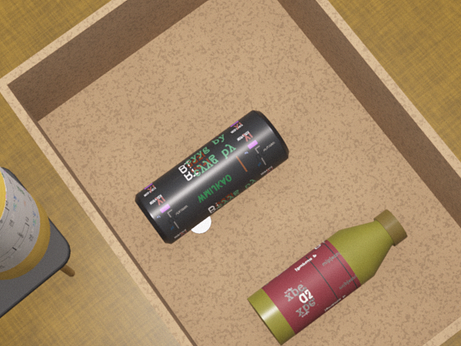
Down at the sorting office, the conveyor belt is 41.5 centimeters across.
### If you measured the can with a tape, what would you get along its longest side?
It's 13.4 centimeters long.

